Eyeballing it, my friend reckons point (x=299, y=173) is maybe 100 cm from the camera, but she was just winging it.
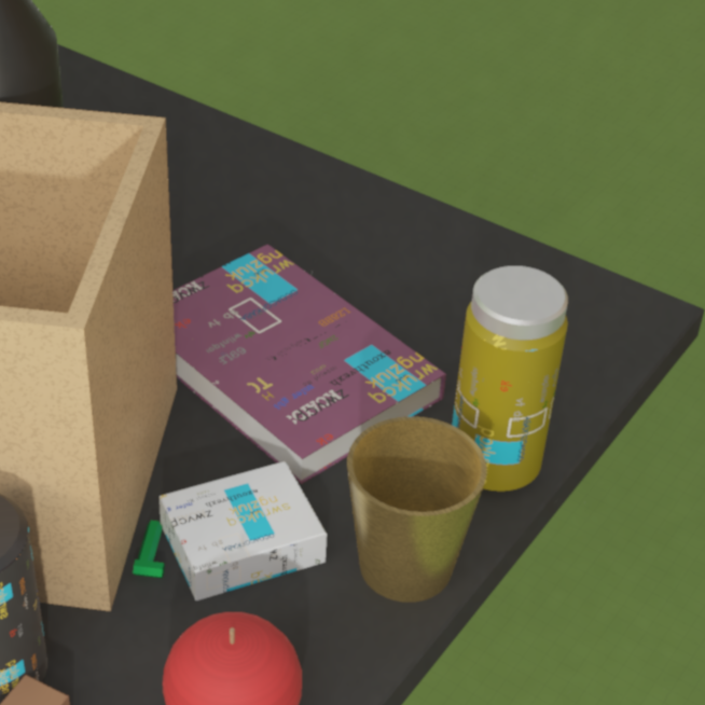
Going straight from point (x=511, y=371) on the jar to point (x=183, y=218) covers 38.8 cm.
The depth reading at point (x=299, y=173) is 123.6 cm.
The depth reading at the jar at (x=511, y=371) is 89.1 cm.
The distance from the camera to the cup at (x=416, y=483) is 90.9 cm.
